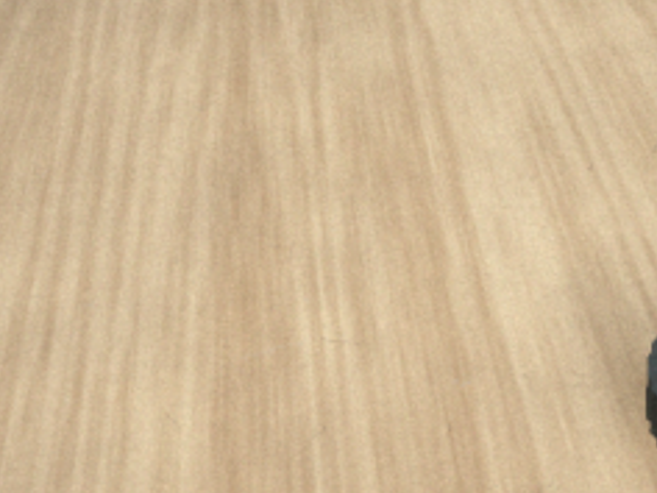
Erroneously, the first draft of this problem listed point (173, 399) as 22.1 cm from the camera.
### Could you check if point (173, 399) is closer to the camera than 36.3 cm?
yes

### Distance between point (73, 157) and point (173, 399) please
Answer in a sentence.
The Euclidean distance from point (73, 157) to point (173, 399) measures 14.3 cm.

